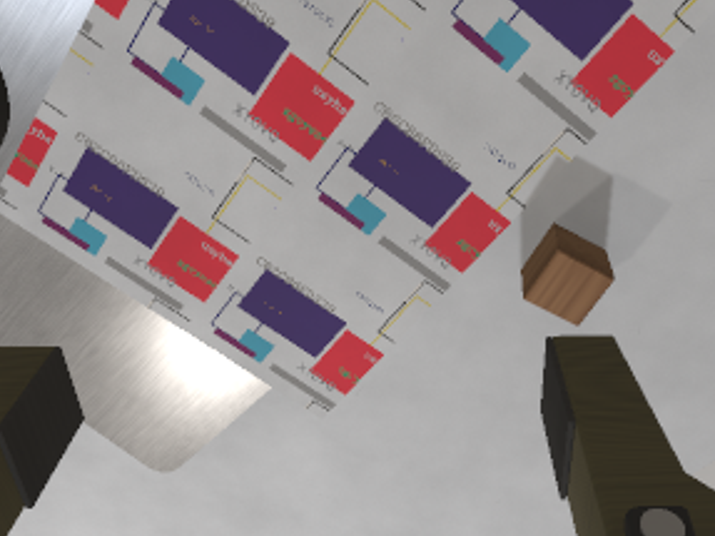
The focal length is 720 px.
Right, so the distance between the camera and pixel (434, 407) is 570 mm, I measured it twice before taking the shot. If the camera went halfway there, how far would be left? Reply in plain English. That comes to 285 mm.
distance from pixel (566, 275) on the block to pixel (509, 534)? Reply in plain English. A straight line from pixel (566, 275) on the block to pixel (509, 534) would be 290 mm long.
